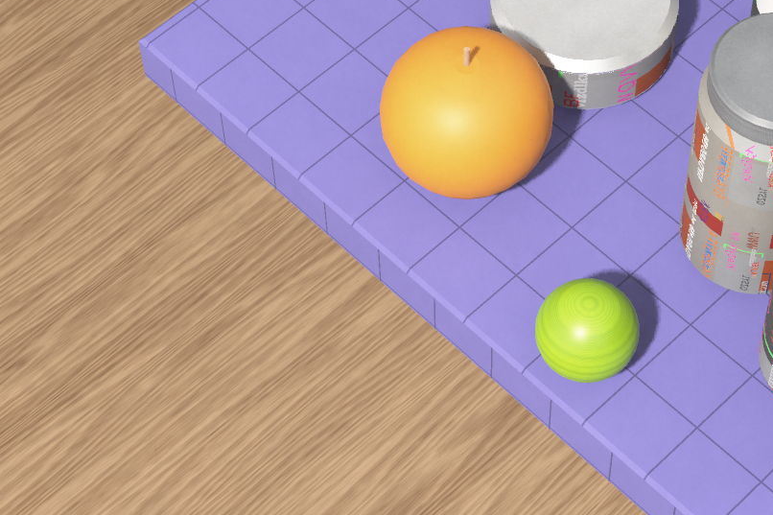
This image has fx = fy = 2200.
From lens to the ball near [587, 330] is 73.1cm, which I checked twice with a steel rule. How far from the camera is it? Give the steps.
Distance from the camera ≈ 73.1 cm, as given
No estimate is needed, so the answer is 73.1 cm.
